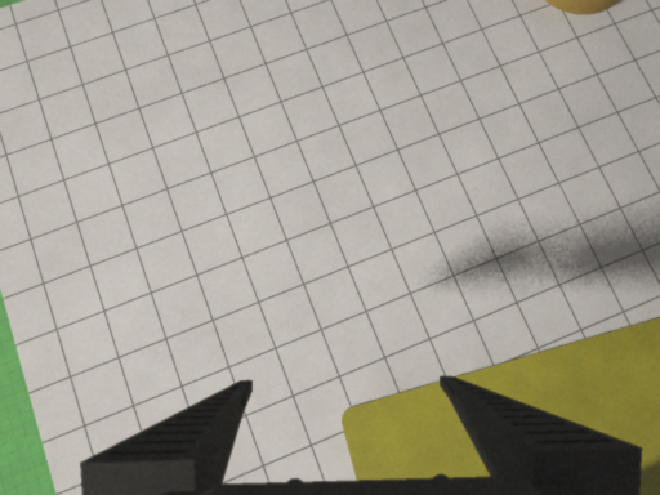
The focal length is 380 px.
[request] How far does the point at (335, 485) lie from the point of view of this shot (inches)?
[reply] 3.3 in
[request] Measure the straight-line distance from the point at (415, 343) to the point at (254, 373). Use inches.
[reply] 4.7 in
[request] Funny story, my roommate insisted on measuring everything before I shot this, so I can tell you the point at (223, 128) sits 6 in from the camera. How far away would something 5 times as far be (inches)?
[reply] 30 in
